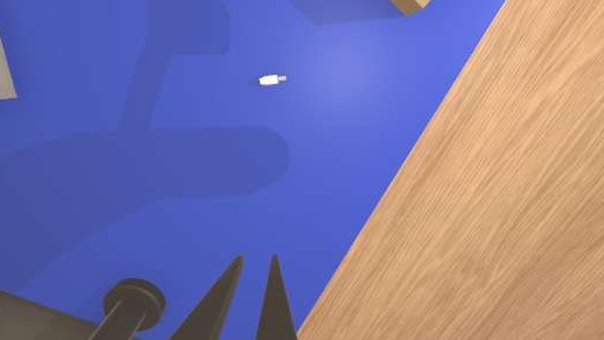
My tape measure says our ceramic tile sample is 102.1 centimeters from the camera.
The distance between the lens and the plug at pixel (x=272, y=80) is 40.1 centimeters.
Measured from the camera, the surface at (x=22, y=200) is 47.2 centimeters away.
